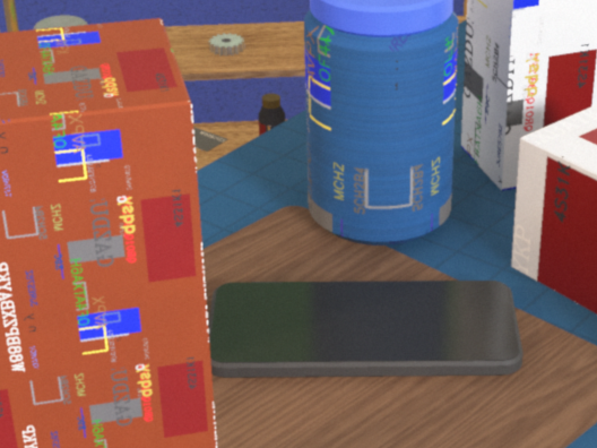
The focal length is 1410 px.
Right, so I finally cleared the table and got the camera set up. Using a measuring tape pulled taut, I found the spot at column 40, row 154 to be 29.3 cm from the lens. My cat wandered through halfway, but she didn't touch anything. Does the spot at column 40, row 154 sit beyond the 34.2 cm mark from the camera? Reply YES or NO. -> NO
